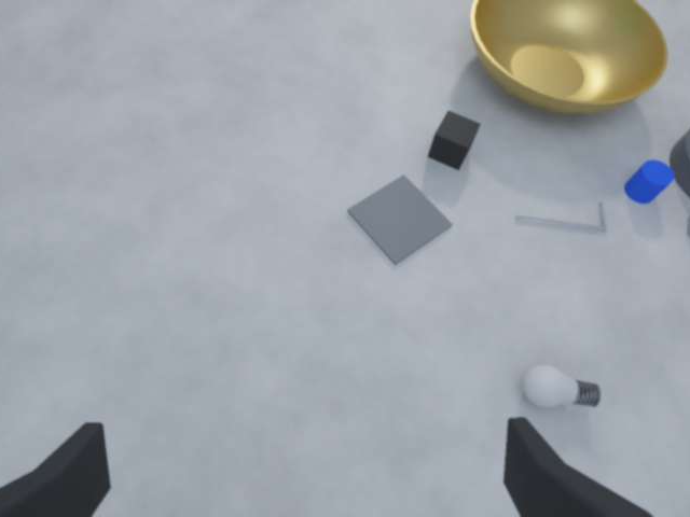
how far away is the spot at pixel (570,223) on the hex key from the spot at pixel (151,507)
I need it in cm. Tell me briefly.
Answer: 38 centimeters or so.
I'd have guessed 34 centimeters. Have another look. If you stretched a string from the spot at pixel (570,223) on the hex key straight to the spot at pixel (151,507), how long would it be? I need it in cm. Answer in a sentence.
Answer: It comes to 38 centimeters.
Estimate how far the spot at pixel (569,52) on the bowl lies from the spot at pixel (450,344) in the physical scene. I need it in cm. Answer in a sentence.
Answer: That's roughly 35.3 centimeters.
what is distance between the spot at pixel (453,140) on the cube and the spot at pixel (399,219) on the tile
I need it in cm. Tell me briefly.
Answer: Roughly 8.2 centimeters.
